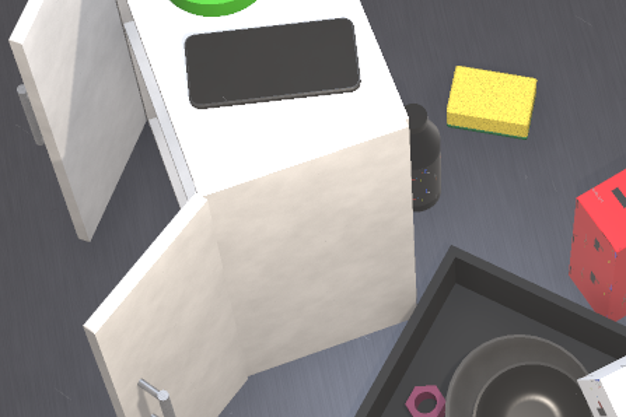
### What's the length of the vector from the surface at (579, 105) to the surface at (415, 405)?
~0.42 m.

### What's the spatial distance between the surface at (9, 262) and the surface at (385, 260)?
~0.47 m.

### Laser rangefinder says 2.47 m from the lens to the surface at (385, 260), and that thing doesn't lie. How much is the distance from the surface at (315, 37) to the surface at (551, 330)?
~0.54 m.

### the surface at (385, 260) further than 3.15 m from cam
No.

